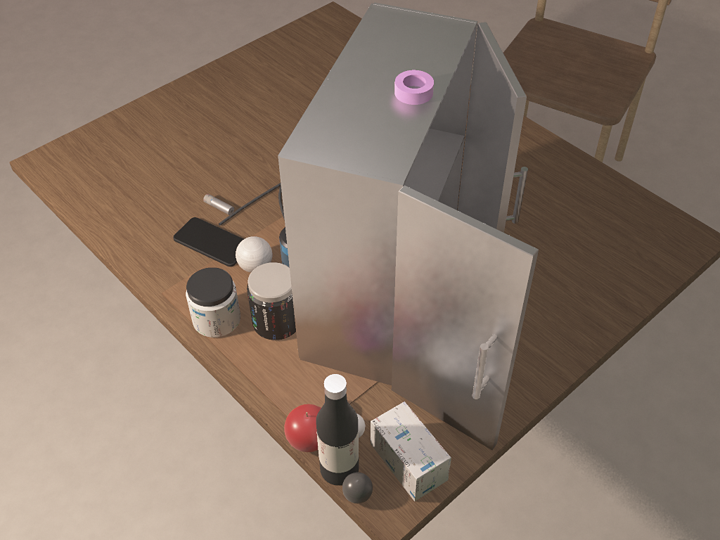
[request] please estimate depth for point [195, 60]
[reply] 356.7 cm
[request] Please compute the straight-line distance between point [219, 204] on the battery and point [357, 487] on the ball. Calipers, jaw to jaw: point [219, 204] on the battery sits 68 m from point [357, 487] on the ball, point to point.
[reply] It looks closer to 68 cm, so I'd double-check that 68 m.
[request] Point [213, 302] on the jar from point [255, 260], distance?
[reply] 15.2 cm
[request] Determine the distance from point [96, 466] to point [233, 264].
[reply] 102.5 cm
